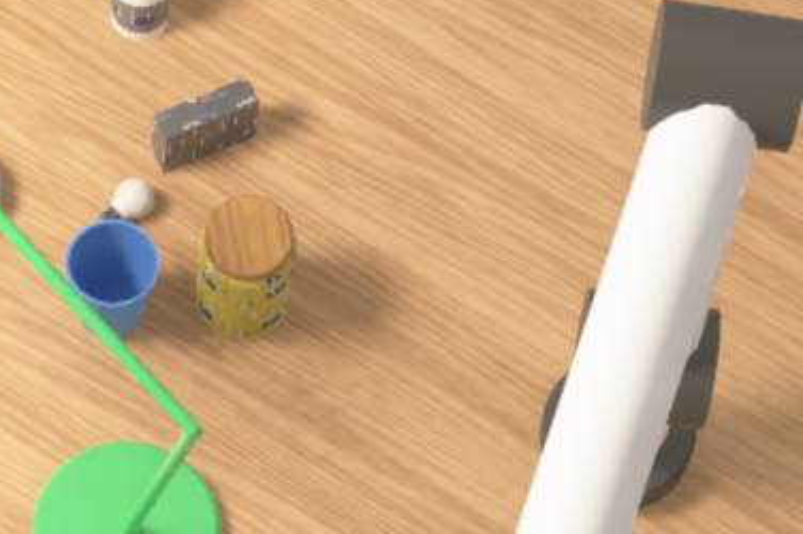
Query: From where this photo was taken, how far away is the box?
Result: 3.33 m
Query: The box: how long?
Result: 0.1 m
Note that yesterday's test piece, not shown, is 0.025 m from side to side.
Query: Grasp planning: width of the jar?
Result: 0.08 m
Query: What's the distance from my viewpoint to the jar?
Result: 3.2 m
